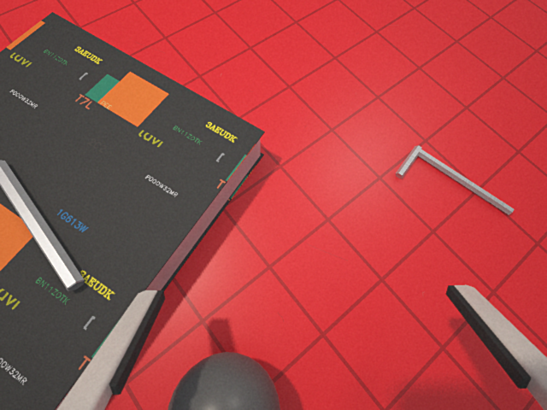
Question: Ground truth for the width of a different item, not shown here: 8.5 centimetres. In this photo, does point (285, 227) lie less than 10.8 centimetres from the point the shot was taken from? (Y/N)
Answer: N

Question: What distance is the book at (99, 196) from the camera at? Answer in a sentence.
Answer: The book at (99, 196) sits about 13.8 centimetres away.

